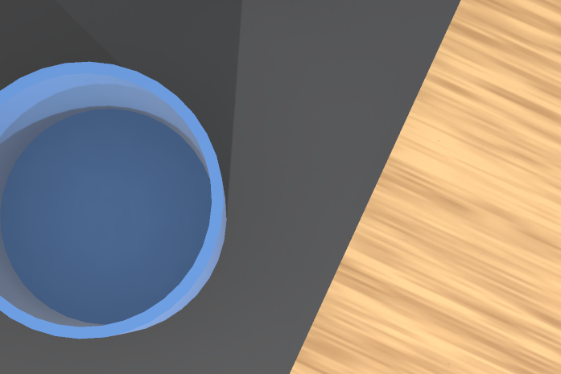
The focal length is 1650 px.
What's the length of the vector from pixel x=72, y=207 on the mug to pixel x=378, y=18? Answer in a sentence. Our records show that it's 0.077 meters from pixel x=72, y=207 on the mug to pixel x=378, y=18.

It's 0.077 meters.

